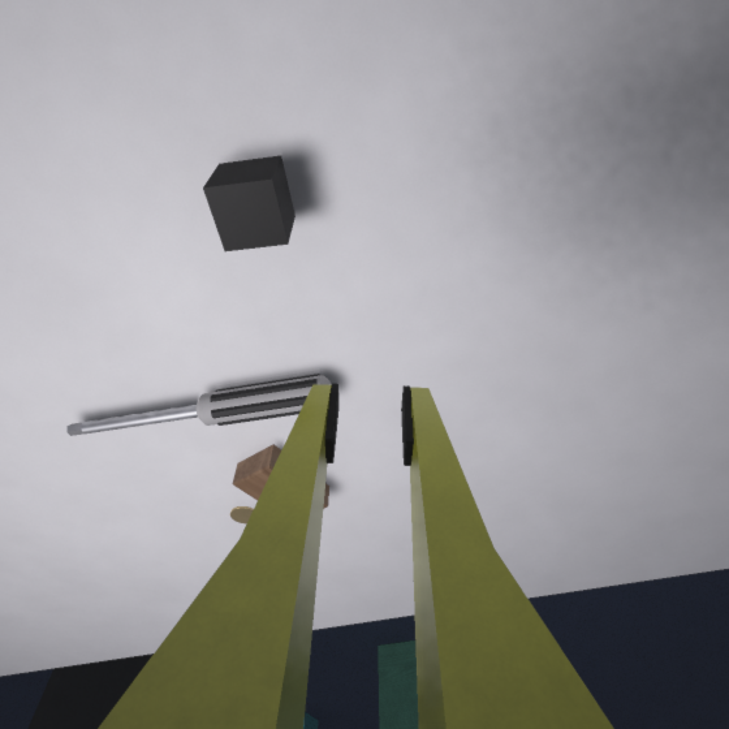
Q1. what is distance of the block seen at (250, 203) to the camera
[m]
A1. 0.181 m

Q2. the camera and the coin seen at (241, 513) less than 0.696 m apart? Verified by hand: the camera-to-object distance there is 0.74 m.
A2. no

